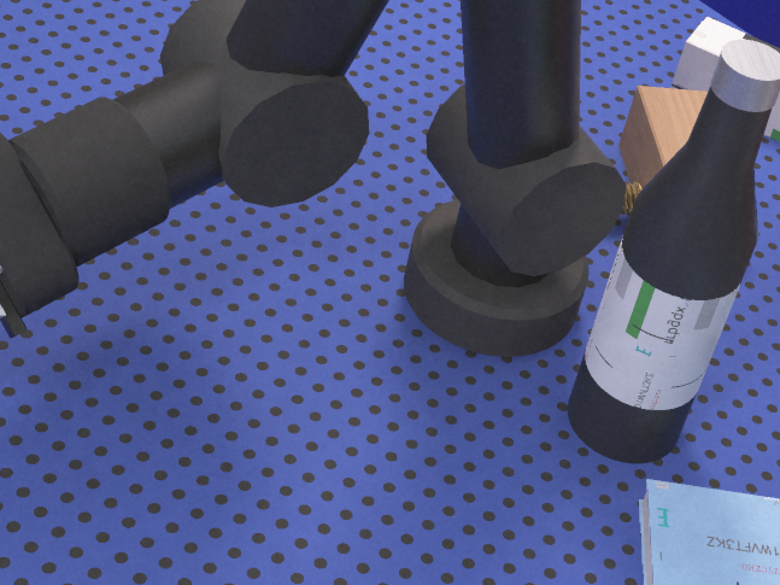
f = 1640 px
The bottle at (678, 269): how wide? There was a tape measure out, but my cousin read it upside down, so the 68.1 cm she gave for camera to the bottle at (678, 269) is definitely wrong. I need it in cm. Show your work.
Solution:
Distance ~ 75.7 cm
Endpoints: (626, 230), (744, 271)
Apparent size = sqrt((744 - 626)**2 + (271 - 230)**2) = 125 px
Actual size = distance * apparent size / focal length = 75.7 * 125 / 1640 = 5.8 cm
